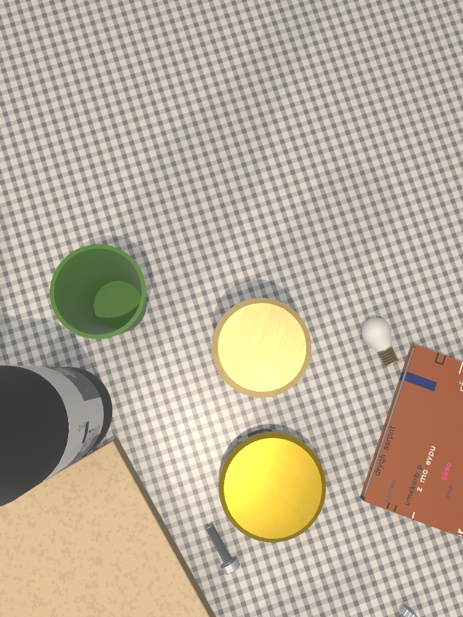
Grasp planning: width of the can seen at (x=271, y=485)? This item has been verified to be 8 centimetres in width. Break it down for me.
True size = 8.0 cm (as stated)
So the width is 8.0 cm.
